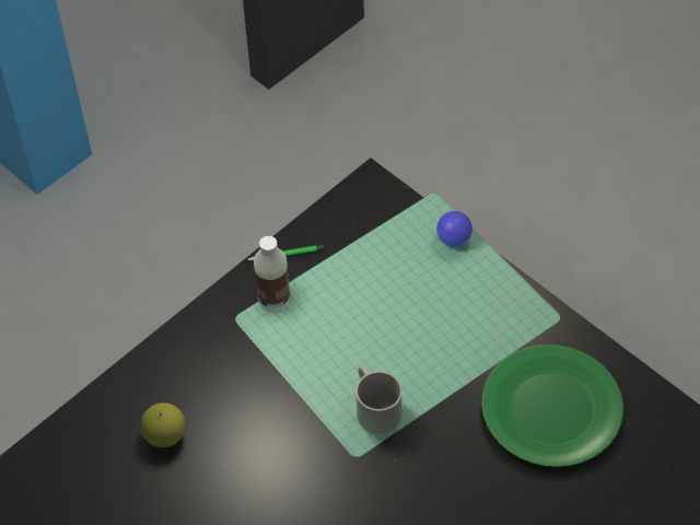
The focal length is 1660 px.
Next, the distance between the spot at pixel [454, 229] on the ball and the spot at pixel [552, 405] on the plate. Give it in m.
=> ~0.38 meters
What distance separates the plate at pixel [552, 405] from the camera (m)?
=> ~2.89 meters
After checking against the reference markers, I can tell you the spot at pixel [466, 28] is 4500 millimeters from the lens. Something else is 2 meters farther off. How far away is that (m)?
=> 6.5 meters
